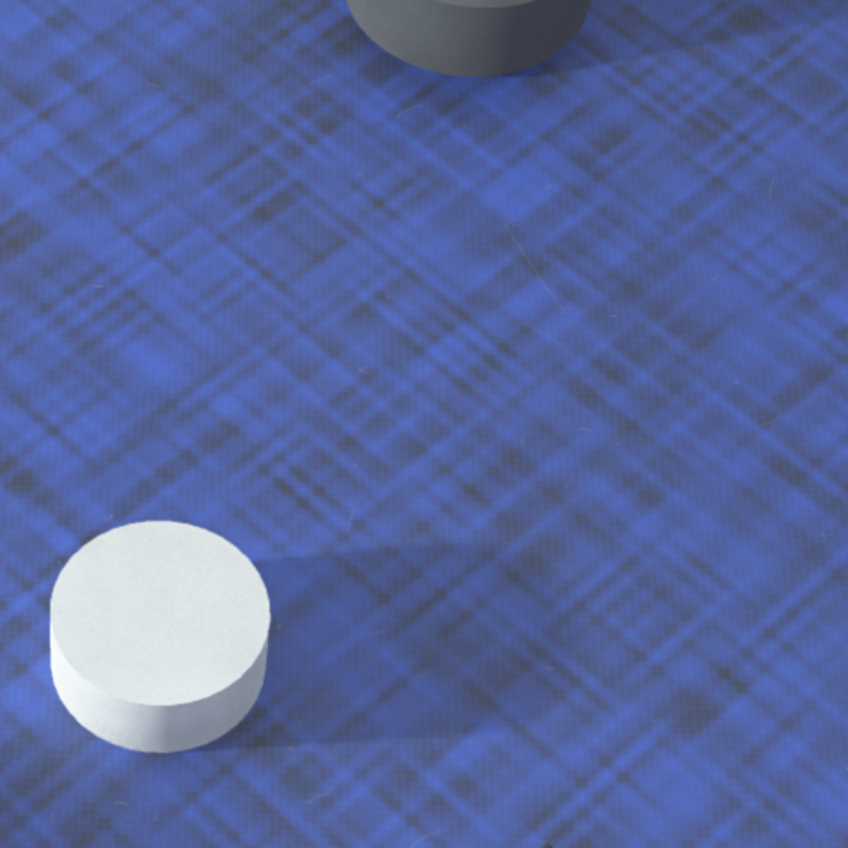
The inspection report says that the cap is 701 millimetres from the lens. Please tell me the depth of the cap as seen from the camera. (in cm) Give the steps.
Distance = 70.1 cm (as stated)
There's nothing to calculate: the depth is 70.1 cm.
